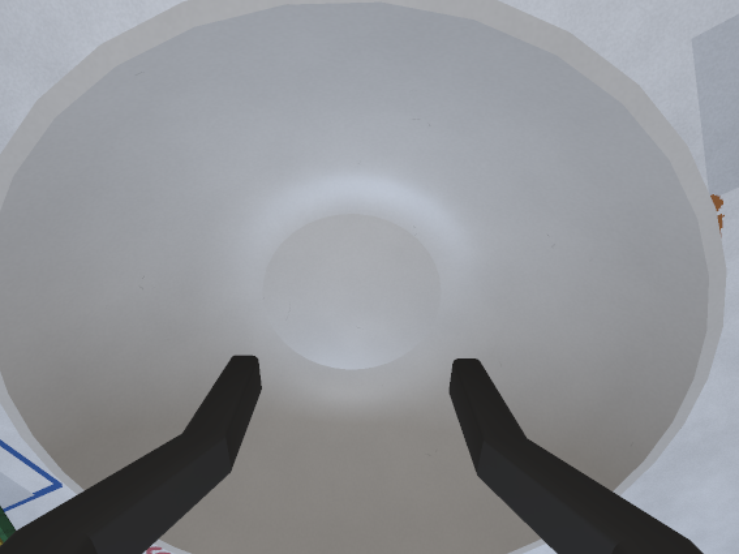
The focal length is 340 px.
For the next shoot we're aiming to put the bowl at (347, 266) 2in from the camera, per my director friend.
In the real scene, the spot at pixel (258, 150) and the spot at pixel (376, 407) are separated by 4in, point to point.
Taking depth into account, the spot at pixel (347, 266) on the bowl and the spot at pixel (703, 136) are 5in apart.
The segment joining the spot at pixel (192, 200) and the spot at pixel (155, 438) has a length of 3in.
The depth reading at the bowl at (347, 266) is 5in.
